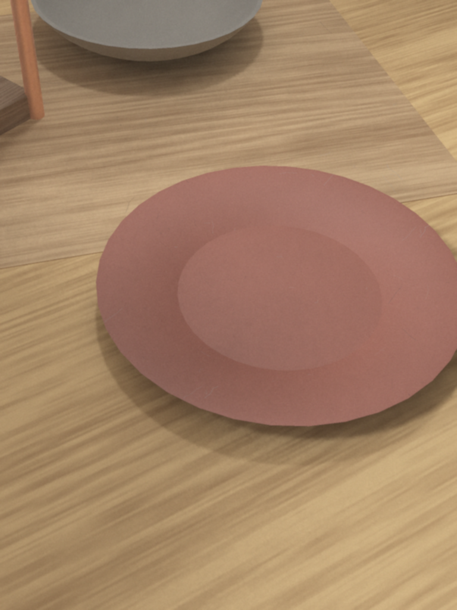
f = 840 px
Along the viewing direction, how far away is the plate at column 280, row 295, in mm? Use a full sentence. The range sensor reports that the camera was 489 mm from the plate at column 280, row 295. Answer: The plate at column 280, row 295 sits 489 mm from the camera.
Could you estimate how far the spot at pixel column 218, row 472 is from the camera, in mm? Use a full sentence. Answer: Measured from the camera, the spot at pixel column 218, row 472 is 410 mm away.
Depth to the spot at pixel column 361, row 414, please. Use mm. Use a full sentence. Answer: The depth of the spot at pixel column 361, row 414 is 415 mm.
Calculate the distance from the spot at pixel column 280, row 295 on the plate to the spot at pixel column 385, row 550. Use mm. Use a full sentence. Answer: The segment joining the spot at pixel column 280, row 295 on the plate and the spot at pixel column 385, row 550 has a length of 163 mm.
